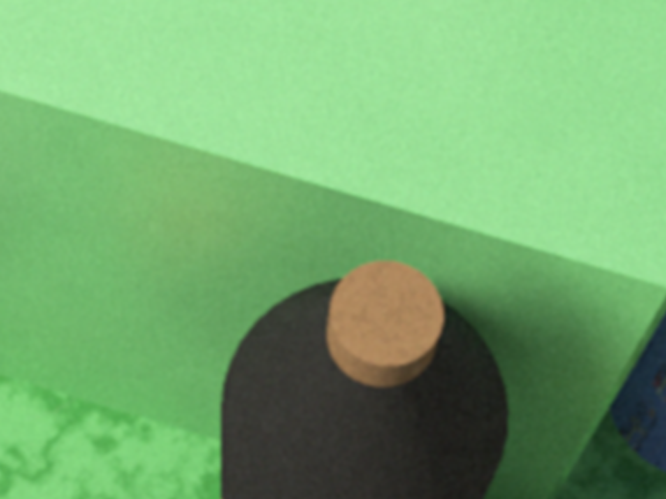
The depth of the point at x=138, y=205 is 593 mm.
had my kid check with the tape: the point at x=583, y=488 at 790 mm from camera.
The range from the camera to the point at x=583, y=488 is 790 mm.
